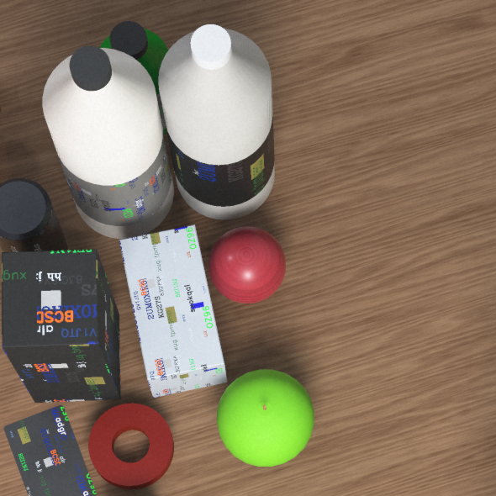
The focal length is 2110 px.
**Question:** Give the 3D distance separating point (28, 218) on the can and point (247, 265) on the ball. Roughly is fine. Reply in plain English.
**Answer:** About 0.2 m, straight-line.

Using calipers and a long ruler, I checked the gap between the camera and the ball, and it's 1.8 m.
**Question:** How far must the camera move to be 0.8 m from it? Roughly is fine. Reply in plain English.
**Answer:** Going by the figure you gave, it's 1 m.

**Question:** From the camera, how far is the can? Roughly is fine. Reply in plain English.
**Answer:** The camera is 1.7 m from the can.

